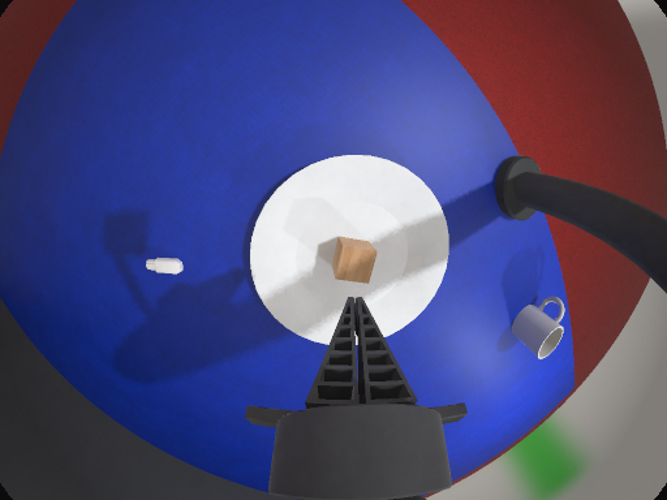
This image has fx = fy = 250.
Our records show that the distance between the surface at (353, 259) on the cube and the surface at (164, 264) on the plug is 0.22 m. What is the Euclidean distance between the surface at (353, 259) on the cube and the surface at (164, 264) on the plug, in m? 0.22 m.
